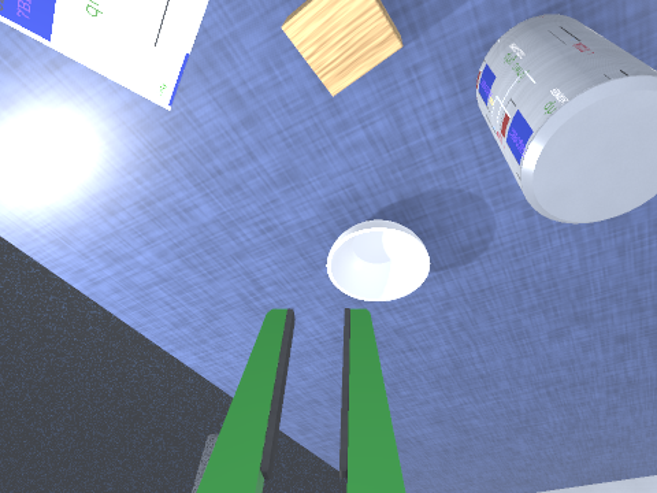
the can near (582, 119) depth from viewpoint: 0.156 metres
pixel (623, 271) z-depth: 0.356 metres
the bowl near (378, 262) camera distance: 0.364 metres
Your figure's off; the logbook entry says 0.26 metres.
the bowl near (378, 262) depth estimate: 0.26 metres
